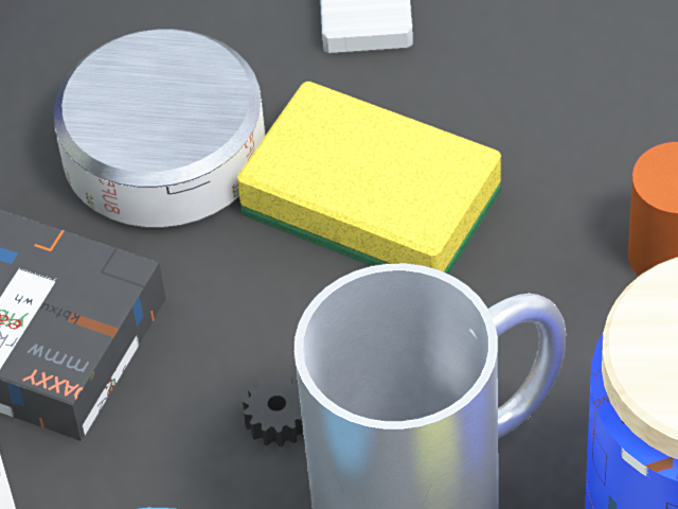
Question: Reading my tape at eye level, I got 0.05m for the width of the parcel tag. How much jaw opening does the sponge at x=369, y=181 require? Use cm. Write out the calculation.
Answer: Distance from the camera ≈ 102.5 cm
Endpoints: (343, 254), (394, 114)
Apparent size = √((394 - 343)² + (254 - 114)²) = 149 px
Focal length ≈ 2540 px
Physical size = distance from the camera · apparent size / focal length = 102.5 · 149 / 2540 = 6.0 cm
